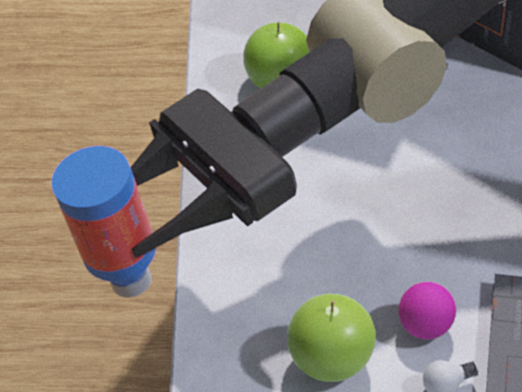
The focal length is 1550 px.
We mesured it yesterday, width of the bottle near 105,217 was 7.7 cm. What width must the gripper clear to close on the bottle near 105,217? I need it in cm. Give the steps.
Physical size ≈ 7.7 cm, as given
So the width is 7.7 cm.
